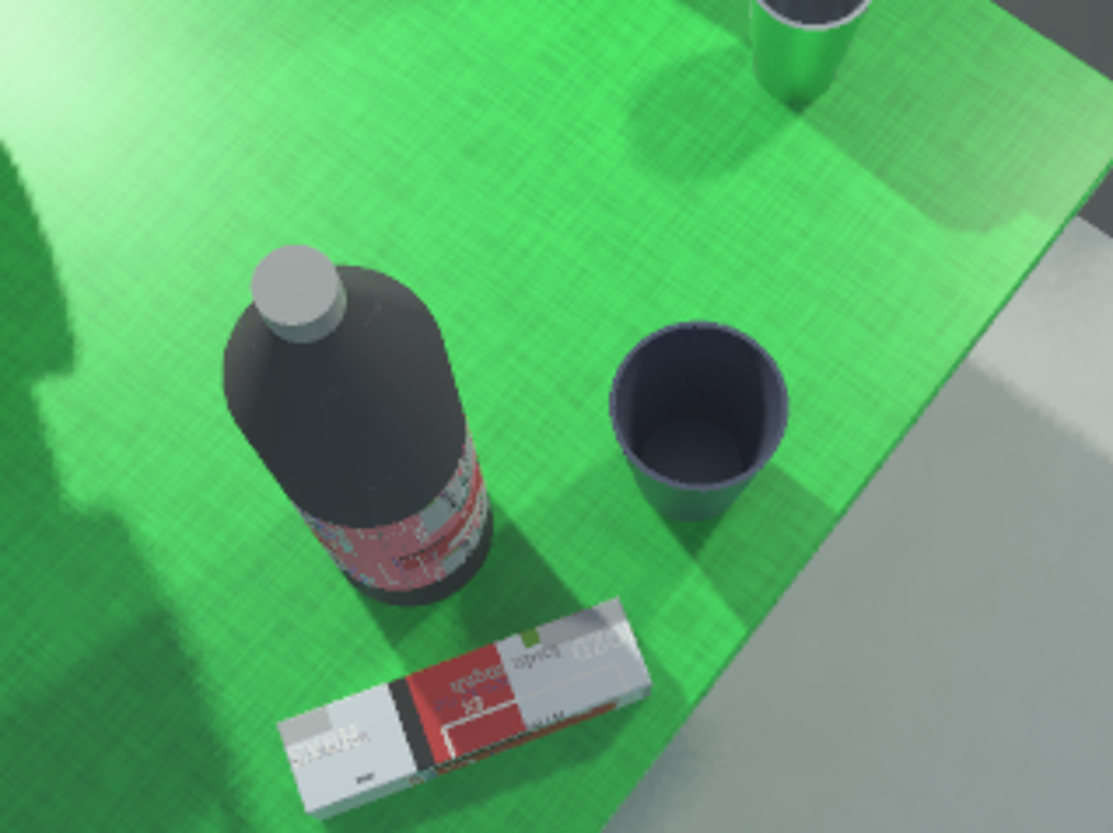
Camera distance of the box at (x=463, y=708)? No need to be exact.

Approximately 78 cm.

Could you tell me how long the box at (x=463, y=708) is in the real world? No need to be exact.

I'd put the box at (x=463, y=708) at 18 cm.

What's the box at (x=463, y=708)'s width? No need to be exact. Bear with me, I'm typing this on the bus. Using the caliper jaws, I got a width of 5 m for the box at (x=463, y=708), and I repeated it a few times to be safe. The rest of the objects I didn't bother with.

I think there's been a mix-up: it looks like 5 cm, not 5 m.

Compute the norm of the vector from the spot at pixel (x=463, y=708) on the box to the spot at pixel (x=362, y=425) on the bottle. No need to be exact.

Around 23 cm.

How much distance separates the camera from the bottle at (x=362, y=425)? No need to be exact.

I'd say 60 cm.

